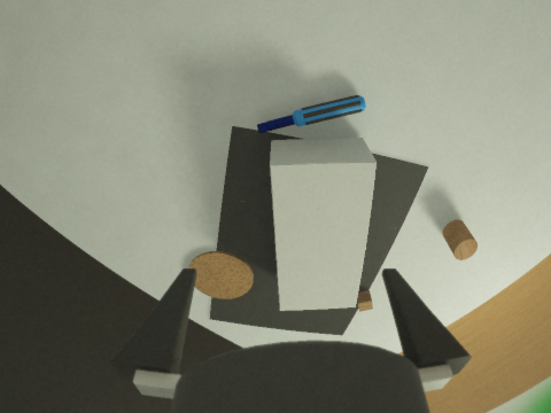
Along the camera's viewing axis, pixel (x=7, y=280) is 483 mm out.
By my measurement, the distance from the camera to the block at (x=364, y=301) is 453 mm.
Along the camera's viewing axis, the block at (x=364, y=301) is 453 mm out.
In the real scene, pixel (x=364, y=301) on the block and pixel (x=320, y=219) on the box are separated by 197 mm, point to point.
